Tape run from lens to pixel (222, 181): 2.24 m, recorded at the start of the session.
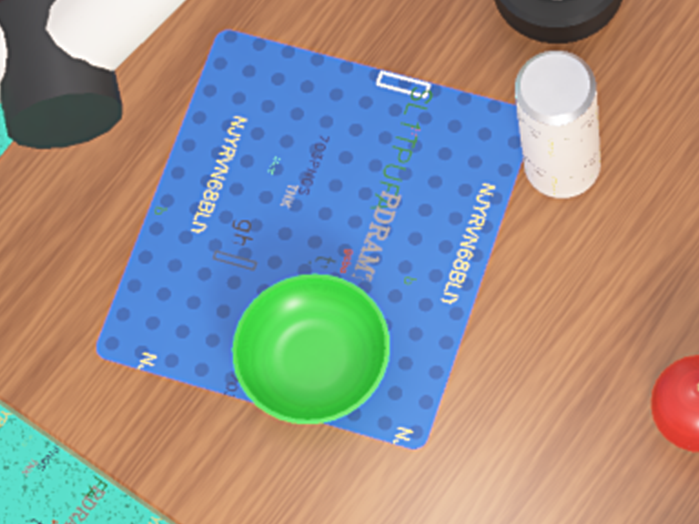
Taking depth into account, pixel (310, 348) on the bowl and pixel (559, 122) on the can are 0.29 m apart.
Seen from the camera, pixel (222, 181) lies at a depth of 2.24 m.
